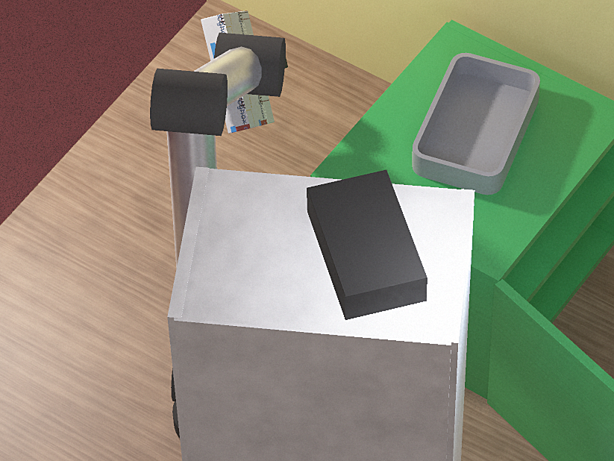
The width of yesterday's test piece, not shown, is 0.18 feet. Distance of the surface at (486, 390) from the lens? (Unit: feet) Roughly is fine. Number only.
12
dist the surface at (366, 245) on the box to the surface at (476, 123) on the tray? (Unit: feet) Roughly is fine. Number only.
3
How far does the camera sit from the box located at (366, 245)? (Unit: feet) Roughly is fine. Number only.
9
